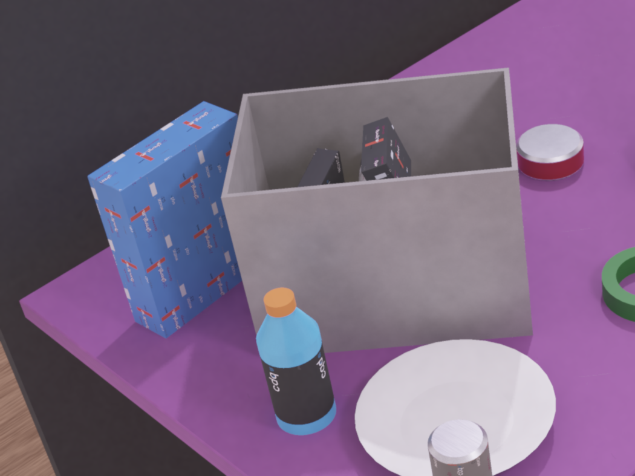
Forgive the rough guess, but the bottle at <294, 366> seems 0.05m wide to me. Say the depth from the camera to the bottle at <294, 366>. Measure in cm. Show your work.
True size ≈ 6.2 cm
Opposite edges: (263, 368), (324, 353)
Size in the image = √((324 − 263)² + (368 − 353)²) = 63 px
Focal length ≈ 1340 px
Depth = focal length × true size ÷ size in the image = 1340 × 6.2 ÷ 63 = 131.9 cm
